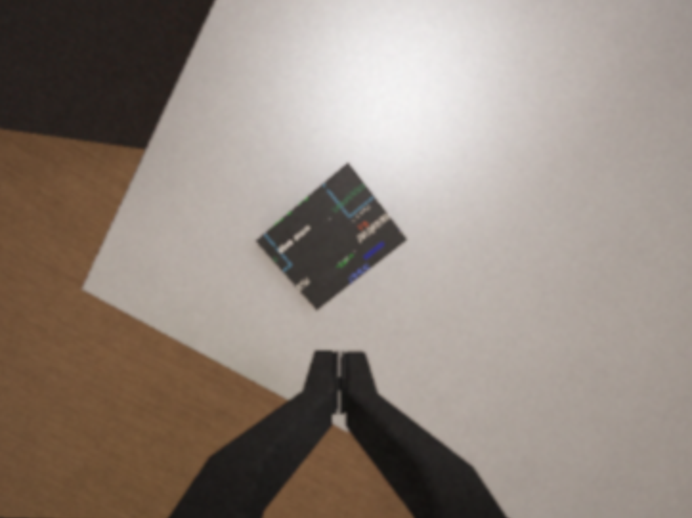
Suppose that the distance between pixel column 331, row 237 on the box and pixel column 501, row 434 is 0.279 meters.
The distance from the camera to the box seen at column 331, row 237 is 0.317 meters.
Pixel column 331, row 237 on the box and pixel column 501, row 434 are 0.279 meters apart.
